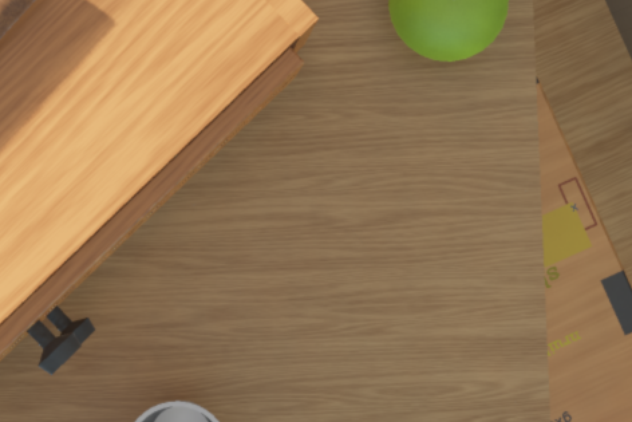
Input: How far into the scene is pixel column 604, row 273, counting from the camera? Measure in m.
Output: 1.41
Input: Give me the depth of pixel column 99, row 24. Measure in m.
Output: 1.14
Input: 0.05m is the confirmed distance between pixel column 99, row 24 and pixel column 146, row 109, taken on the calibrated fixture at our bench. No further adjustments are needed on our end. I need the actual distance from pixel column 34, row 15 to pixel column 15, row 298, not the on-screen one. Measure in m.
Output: 0.15
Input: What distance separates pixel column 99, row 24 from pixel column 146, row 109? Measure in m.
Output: 0.05
